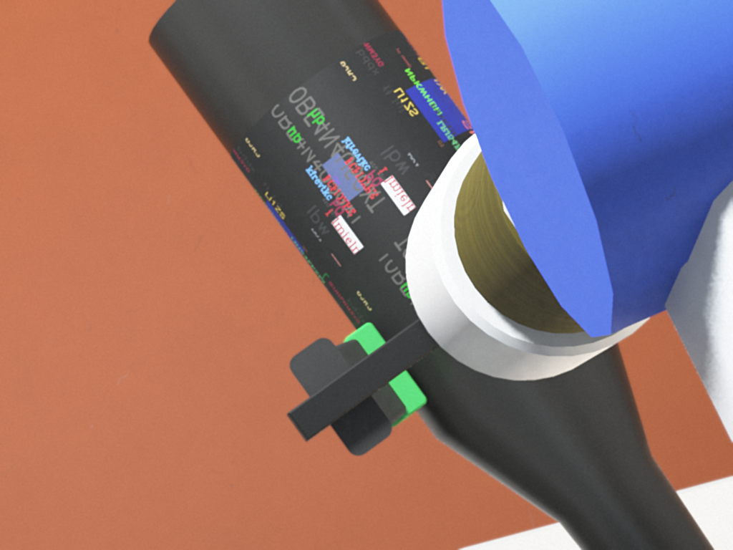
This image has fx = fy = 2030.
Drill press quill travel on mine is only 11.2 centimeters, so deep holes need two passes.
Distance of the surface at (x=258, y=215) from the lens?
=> 162.8 centimeters
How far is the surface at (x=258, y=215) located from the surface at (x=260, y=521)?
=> 24.7 centimeters
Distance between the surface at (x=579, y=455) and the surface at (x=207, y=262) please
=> 108.9 centimeters
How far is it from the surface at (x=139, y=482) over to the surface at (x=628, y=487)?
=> 105.3 centimeters
